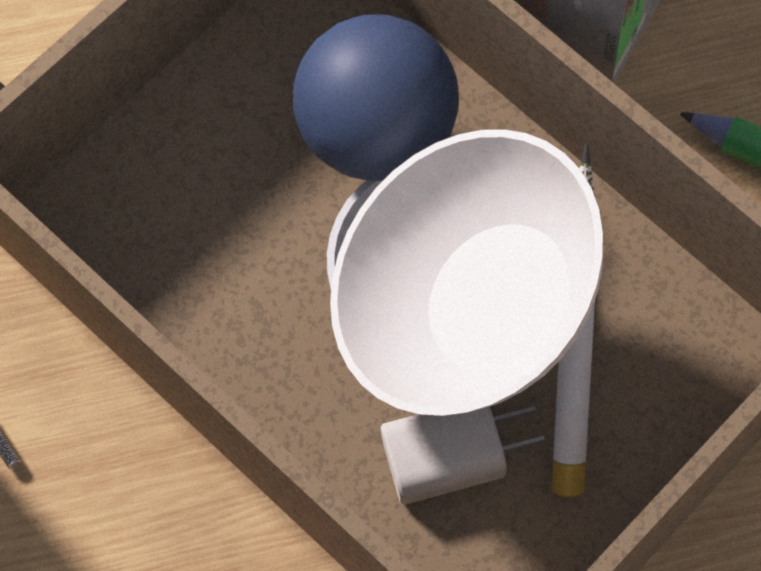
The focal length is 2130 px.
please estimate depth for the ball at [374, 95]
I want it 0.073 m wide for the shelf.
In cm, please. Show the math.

Real size ≈ 6.5 cm
Edge pixels: (303, 138), (441, 49)
Size in the image = √((441 − 303)² + (138 − 49)²) = 164 px
Distance = focal length × real size / size in the image = 2130 × 6.5 / 164 = 84.4 cm
